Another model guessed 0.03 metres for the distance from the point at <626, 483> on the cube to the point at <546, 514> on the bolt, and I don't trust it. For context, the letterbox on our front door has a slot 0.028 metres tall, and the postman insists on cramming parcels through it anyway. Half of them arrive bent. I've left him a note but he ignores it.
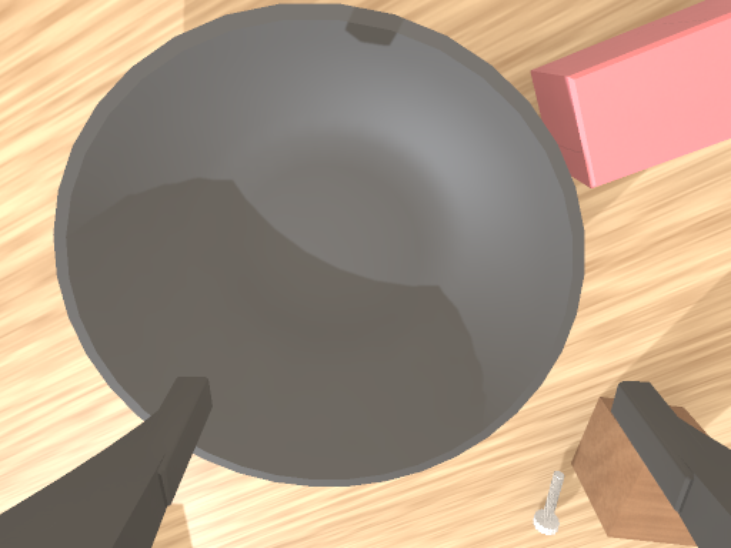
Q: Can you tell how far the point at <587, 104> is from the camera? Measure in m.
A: 0.112 metres.
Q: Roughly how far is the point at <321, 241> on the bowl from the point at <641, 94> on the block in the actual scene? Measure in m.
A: 0.089 metres.
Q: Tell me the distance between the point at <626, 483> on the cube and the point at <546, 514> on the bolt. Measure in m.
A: 0.049 metres.
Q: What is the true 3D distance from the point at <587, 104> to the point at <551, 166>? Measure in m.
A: 0.015 metres.
